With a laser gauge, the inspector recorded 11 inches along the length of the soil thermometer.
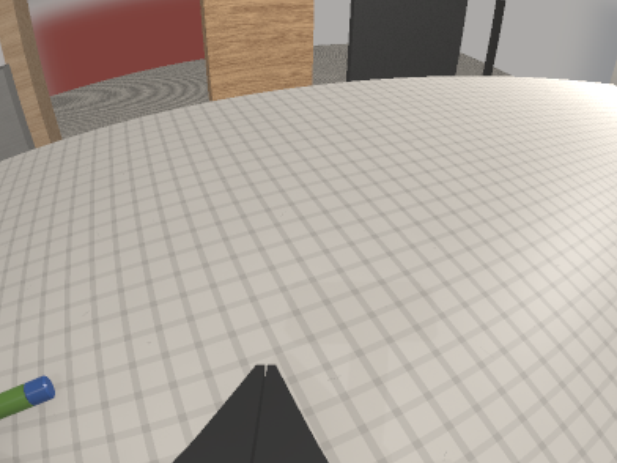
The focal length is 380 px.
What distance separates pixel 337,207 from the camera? Measured from the camera, pixel 337,207 is 10.1 inches away.
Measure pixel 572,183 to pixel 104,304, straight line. From pixel 572,183 to pixel 104,304 it is 15.5 inches.
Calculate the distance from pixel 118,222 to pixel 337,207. The direct distance between pixel 118,222 and pixel 337,207 works out to 5.9 inches.
